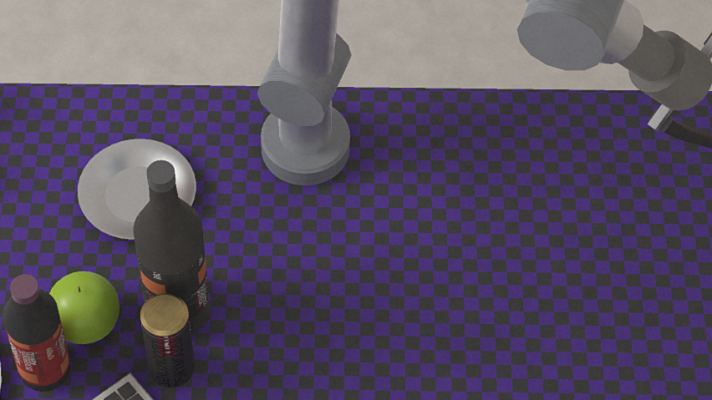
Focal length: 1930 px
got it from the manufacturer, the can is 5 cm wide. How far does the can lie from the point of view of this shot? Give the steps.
Physical size = 5.0 cm (as stated)
Edges: (145, 343), (190, 337)
Apparent size = √((190 - 145)² + (343 - 337)²) = 45 px
Distance = focal length × physical size / apparent size = 1930 × 5.0 / 45 = 214.4 cm
